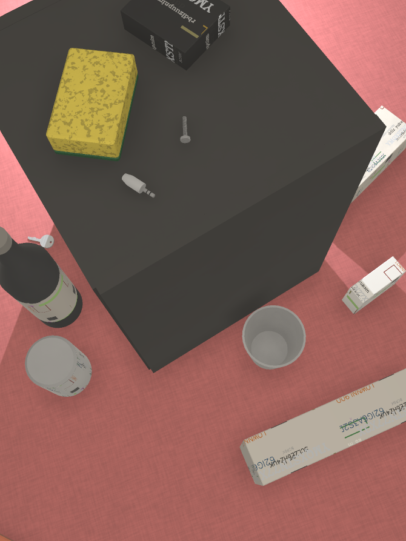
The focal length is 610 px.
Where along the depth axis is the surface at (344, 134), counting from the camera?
58.4 cm
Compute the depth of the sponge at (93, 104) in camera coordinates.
56.5 cm
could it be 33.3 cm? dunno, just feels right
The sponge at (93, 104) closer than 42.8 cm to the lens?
nope
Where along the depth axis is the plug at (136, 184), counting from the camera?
56.4 cm
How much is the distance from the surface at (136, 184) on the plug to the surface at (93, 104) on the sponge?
8.4 cm
